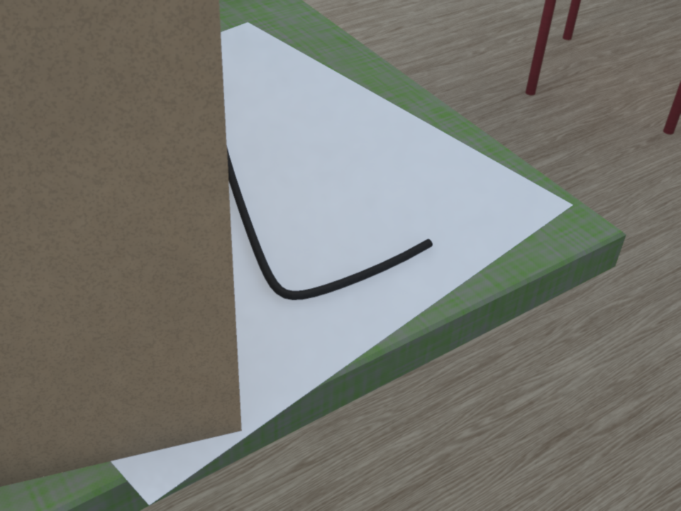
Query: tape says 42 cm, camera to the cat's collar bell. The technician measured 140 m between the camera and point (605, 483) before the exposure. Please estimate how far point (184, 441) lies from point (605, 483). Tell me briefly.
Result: They're about 119 cm apart.
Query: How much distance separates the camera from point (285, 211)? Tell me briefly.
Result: 50.8 cm.
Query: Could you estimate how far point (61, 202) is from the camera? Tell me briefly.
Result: It's about 27.8 cm away.
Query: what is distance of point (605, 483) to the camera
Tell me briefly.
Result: I think there's been a mix-up: it looks like 141.1 cm, not 140 m.
